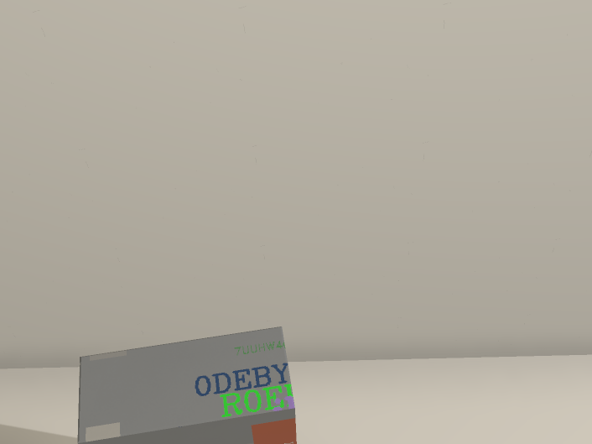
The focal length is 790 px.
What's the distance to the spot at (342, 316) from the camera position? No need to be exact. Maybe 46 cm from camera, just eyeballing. Its depth is about 52 cm.
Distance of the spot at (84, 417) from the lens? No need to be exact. I'd say 34 cm.
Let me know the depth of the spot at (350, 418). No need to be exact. 54 cm from the camera.
